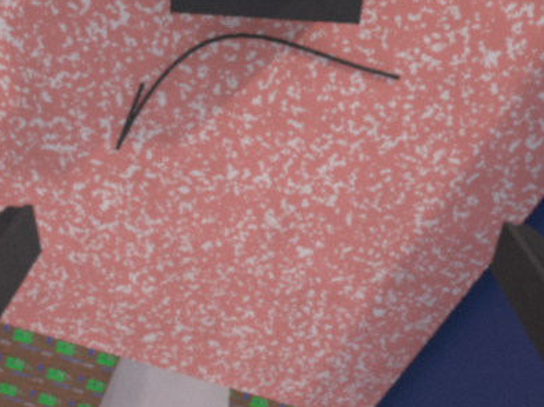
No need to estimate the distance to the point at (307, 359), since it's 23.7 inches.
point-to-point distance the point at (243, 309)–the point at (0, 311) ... 18.5 inches
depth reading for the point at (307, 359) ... 23.7 inches
